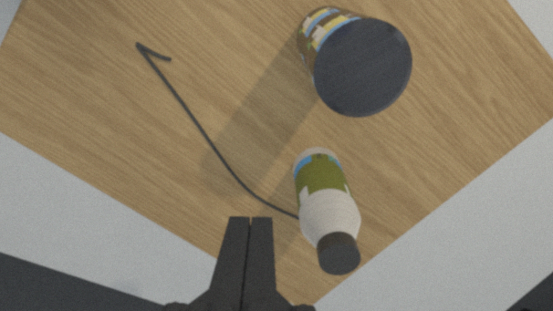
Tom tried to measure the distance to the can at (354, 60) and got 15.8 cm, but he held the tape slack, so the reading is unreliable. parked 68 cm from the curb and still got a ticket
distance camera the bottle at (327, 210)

25.5 cm

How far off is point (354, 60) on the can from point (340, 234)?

12.4 cm

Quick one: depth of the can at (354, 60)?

17.3 cm

